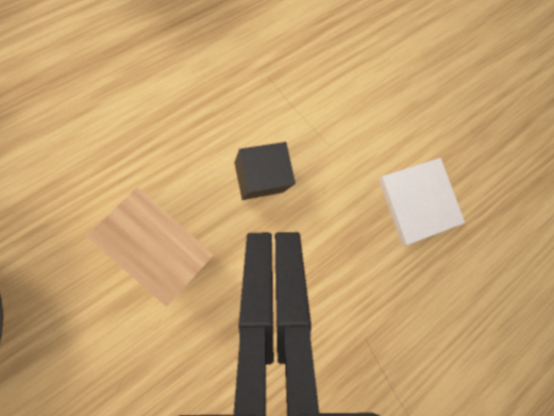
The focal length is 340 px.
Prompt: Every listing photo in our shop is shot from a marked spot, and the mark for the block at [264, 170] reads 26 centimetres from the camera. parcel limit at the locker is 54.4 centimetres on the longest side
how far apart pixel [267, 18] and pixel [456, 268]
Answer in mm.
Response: 302 mm.

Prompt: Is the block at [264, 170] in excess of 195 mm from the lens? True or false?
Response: True.

